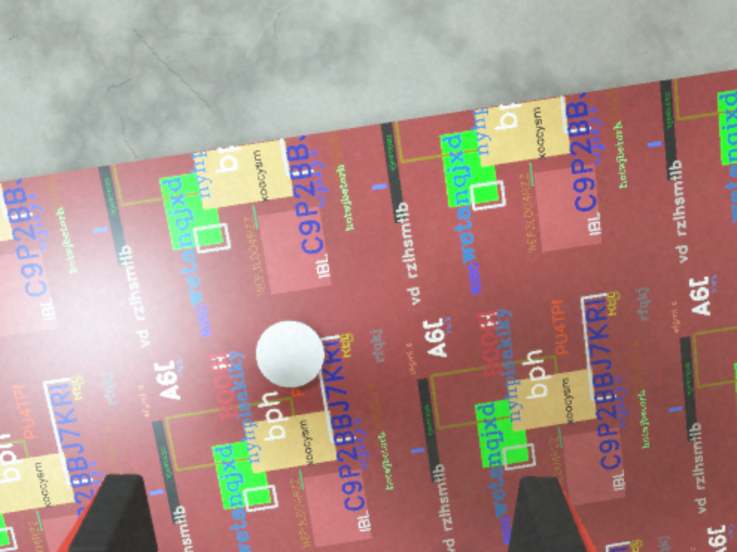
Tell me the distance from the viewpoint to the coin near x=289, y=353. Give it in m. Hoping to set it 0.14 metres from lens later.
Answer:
0.17 metres.
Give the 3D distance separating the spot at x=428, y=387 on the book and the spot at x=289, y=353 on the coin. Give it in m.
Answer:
0.042 metres.
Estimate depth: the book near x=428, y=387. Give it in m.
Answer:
0.175 metres.
